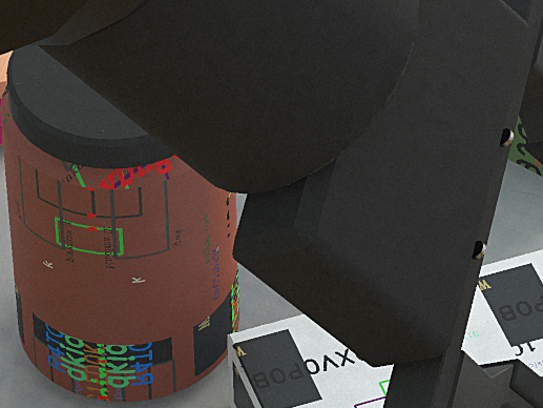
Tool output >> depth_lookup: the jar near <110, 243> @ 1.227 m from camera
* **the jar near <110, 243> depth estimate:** 1.227 m
